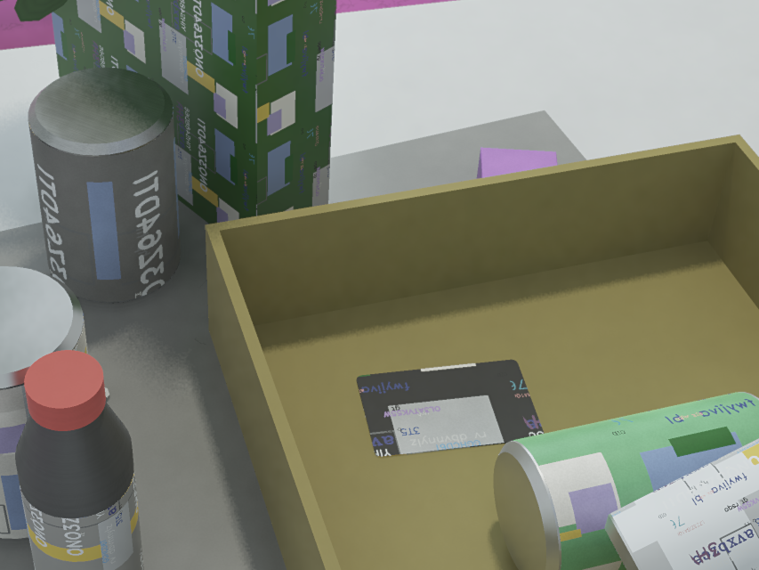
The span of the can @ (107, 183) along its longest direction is 0.126m.
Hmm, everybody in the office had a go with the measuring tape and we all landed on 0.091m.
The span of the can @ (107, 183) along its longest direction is 0.091m.
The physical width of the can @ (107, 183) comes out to 0.052m.
